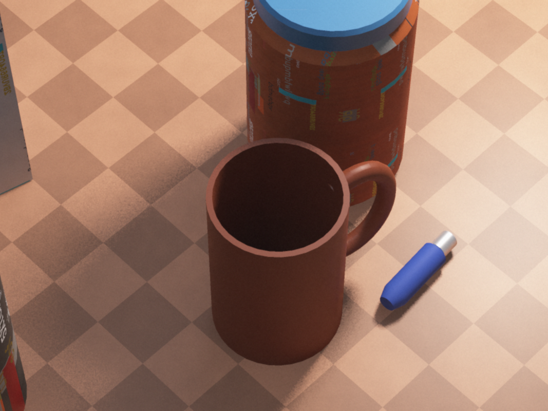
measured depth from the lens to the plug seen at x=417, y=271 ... 915 millimetres
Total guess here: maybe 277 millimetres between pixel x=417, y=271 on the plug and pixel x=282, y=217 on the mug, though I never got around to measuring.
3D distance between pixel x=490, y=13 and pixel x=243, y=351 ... 272 millimetres
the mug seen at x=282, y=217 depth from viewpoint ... 903 millimetres
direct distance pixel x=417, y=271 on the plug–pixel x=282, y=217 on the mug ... 77 millimetres
